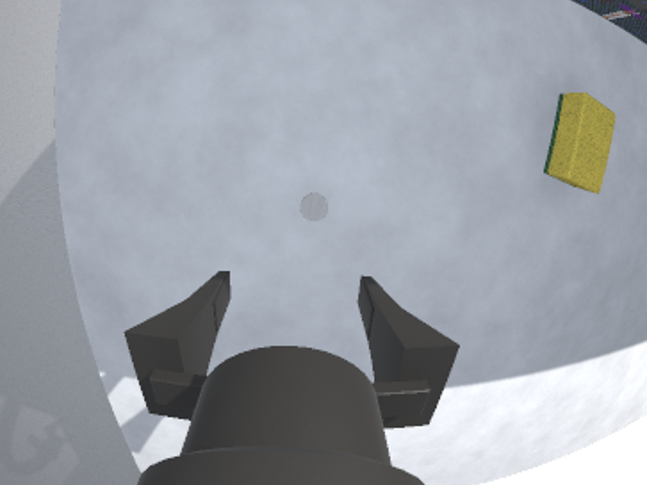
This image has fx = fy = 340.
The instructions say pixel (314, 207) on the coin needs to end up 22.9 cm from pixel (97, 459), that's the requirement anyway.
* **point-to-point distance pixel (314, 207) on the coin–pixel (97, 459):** 249.1 cm
